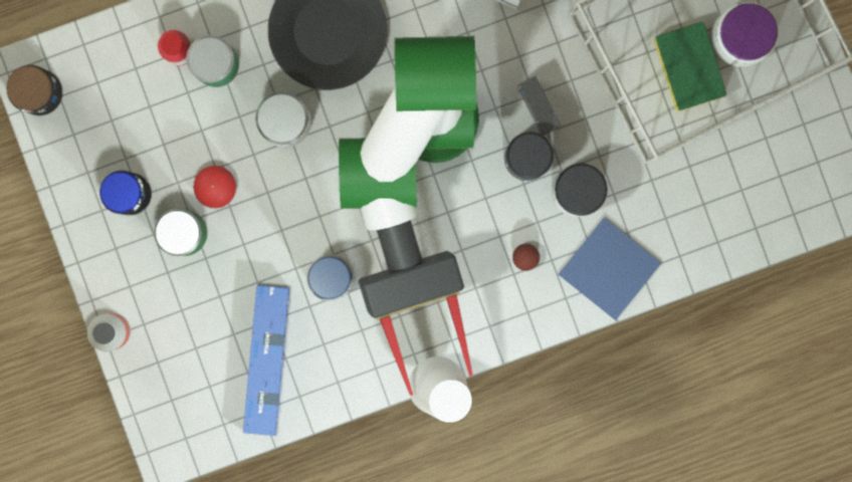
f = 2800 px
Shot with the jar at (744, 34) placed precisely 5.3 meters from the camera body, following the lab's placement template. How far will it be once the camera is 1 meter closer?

4.3 meters

